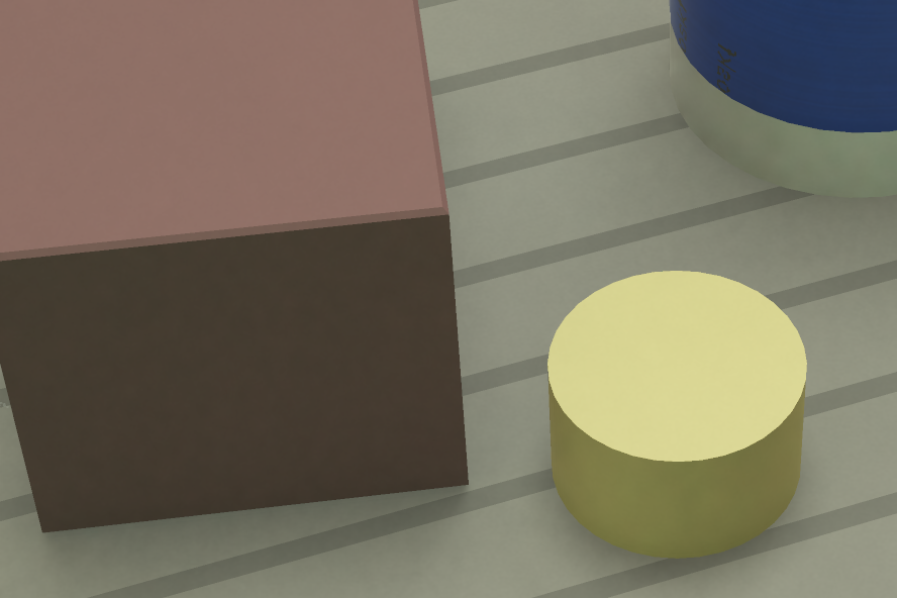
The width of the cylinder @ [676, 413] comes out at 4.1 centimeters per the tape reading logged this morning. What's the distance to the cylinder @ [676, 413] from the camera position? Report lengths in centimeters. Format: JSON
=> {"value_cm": 45.9}
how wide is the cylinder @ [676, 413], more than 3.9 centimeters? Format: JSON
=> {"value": true}
